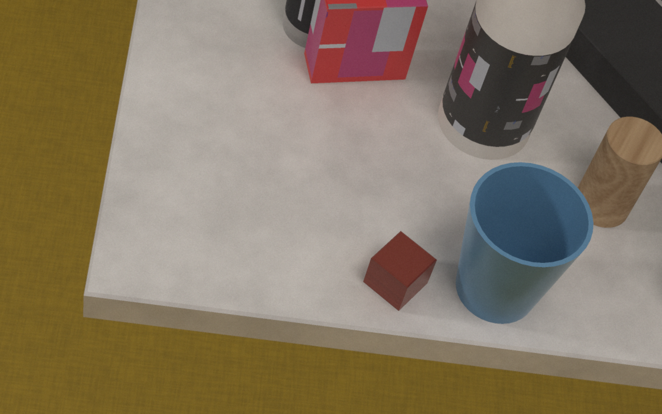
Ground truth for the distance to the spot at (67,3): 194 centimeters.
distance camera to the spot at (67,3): 194 centimeters
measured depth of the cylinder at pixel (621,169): 93 centimeters
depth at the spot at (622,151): 92 centimeters
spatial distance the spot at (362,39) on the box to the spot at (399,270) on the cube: 18 centimeters
